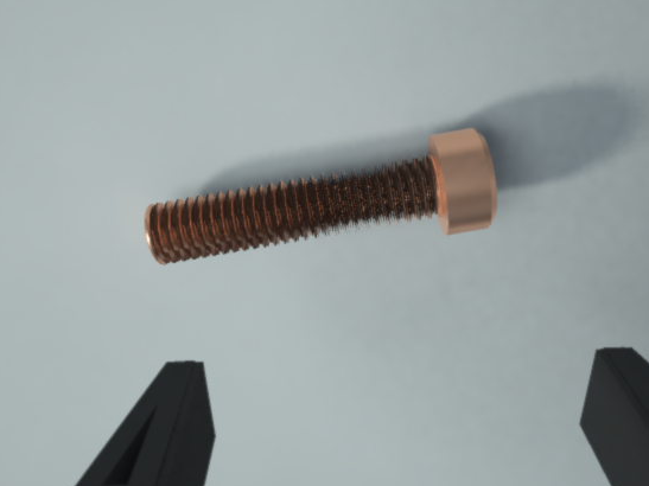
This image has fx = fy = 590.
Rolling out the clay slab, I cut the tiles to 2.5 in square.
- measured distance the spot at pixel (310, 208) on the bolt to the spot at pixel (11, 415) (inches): 5
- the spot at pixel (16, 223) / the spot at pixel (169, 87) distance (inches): 2.3
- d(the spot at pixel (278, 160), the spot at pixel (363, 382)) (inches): 3.1
